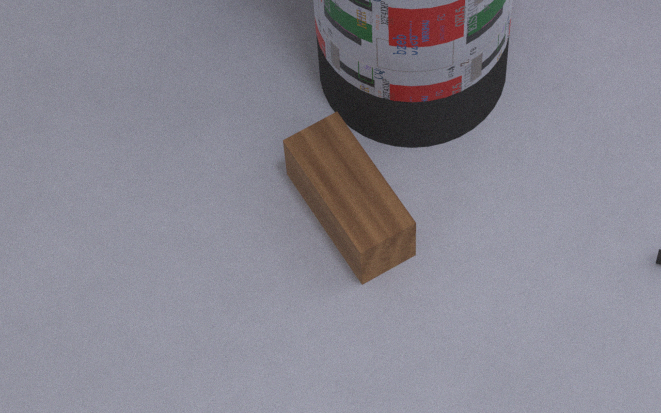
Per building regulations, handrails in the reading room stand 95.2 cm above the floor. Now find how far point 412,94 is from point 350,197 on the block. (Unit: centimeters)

5.3

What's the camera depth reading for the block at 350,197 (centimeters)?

79.3

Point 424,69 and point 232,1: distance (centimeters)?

13.9

